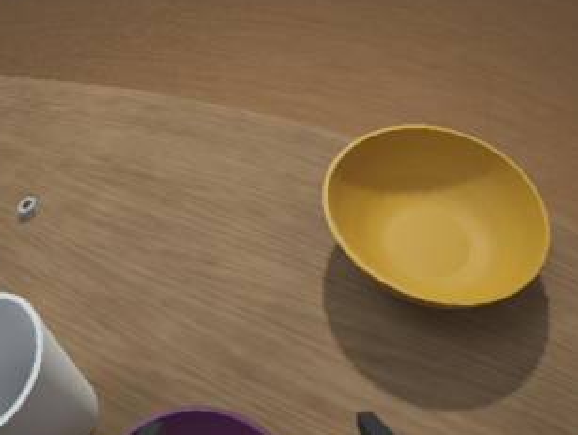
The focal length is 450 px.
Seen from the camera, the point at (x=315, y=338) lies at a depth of 25 cm.
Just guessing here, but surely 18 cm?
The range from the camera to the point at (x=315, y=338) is 25 cm.
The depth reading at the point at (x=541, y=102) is 147 cm.
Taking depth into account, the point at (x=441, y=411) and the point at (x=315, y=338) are 8 cm apart.
